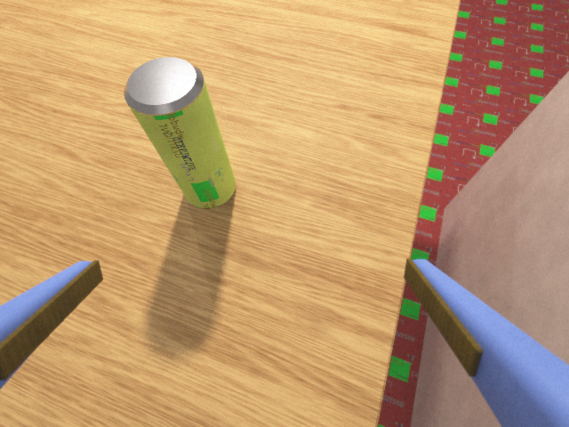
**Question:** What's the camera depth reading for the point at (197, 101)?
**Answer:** Looks like 20.4 cm.

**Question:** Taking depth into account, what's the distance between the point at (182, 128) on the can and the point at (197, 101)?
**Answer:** Around 2.1 cm.

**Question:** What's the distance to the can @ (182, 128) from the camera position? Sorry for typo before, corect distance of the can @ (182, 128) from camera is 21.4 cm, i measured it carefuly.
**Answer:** It's 21.4 cm away.

